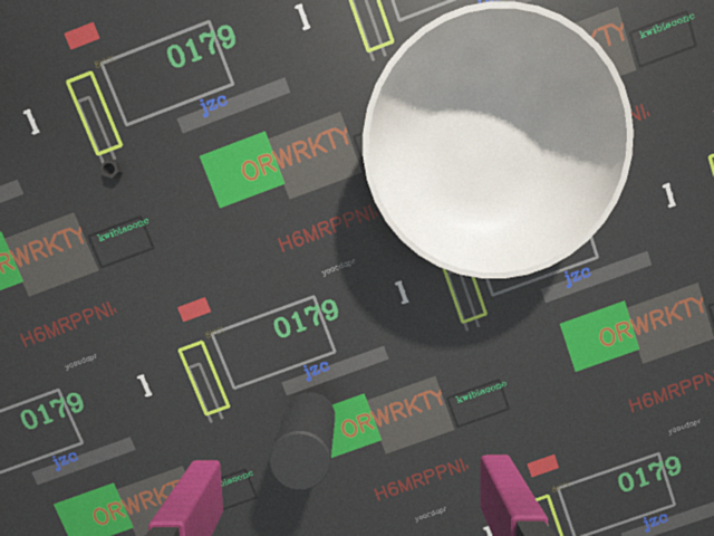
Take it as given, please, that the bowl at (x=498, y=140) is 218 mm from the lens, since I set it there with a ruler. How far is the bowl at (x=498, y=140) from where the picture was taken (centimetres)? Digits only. 21.8
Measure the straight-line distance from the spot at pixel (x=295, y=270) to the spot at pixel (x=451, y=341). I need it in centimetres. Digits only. 9.3
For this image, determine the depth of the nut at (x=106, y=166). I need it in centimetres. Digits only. 22
